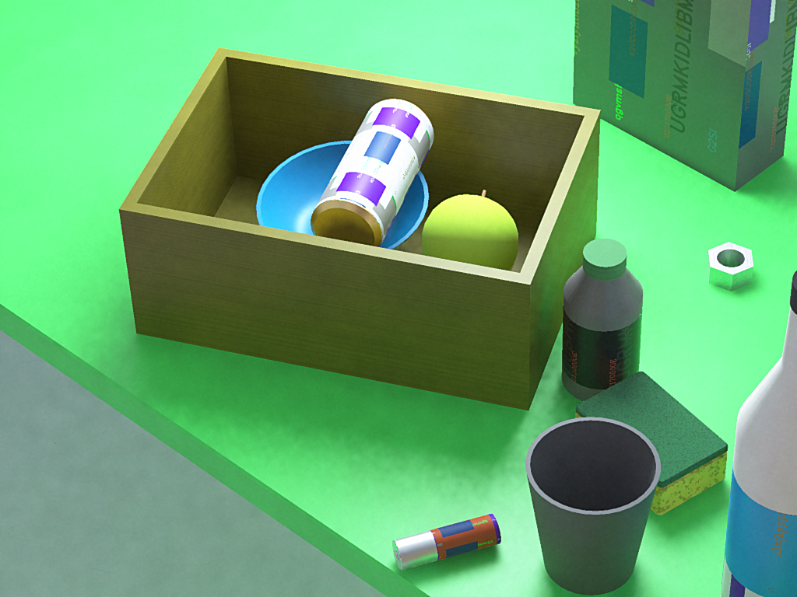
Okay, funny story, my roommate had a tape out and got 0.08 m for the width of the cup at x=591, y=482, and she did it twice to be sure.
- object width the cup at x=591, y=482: 0.08 m
